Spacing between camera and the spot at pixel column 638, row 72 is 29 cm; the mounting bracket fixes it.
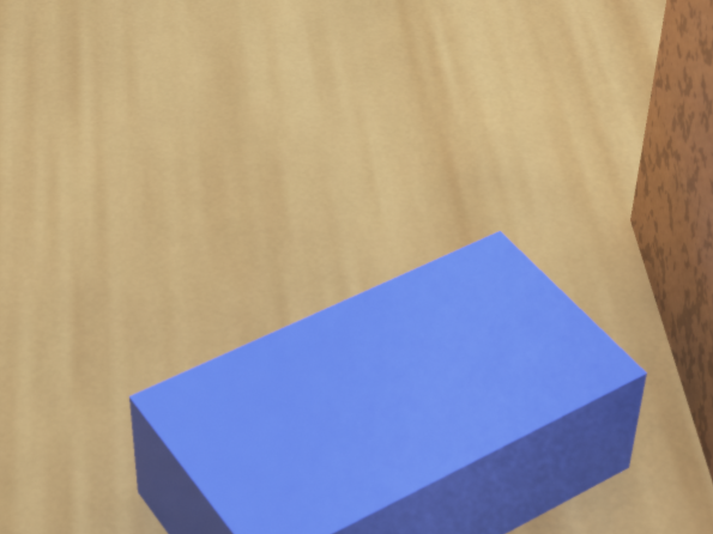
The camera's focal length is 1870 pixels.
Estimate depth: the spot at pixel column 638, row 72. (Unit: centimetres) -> Based on your figure, 29 cm.
